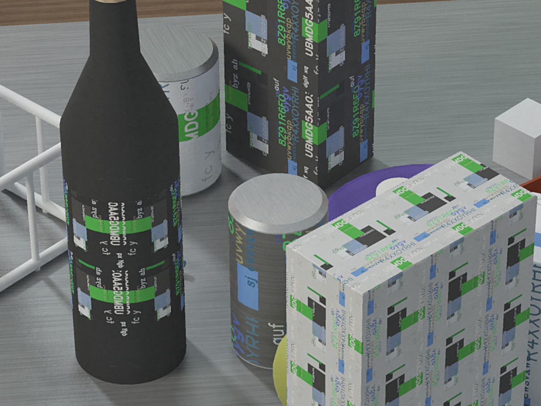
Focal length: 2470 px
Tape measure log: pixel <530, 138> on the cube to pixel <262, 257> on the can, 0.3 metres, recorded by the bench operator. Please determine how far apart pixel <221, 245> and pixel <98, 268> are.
It comes to 0.2 metres.
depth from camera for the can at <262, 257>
It's 1.6 metres away.
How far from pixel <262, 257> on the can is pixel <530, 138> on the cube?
It's 0.3 metres, as stated.
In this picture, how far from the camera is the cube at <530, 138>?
It's 1.8 metres away.
